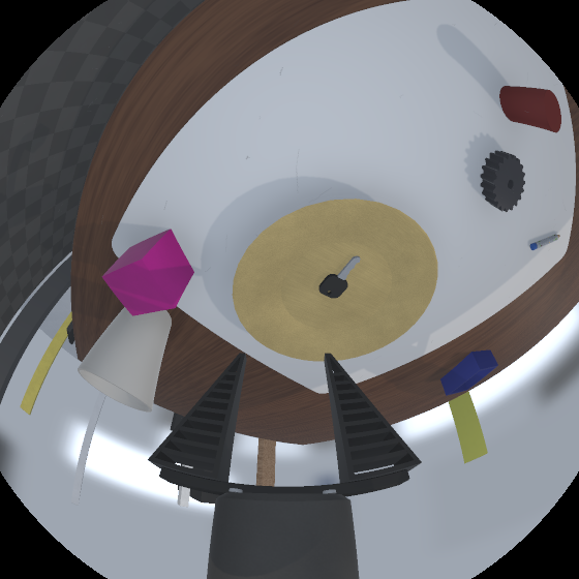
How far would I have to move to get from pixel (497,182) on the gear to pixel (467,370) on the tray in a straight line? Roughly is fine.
about 36cm

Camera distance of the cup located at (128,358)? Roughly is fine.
about 14cm

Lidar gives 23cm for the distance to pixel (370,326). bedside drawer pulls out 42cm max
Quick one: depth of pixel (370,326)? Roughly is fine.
23cm

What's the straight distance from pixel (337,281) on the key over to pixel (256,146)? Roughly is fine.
about 13cm

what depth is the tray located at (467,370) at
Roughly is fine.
about 31cm

